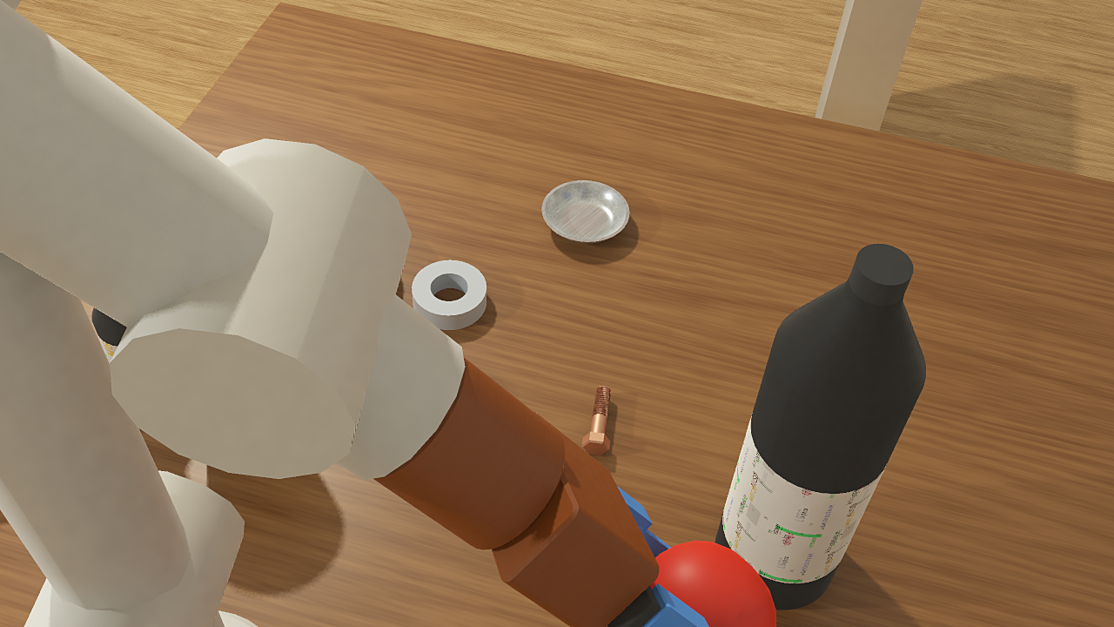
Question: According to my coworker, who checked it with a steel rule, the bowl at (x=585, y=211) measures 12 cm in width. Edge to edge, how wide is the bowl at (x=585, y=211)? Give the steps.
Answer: True span: about 12.0 cm (your figure)
No estimate is needed, so the answer is 12.0 cm.
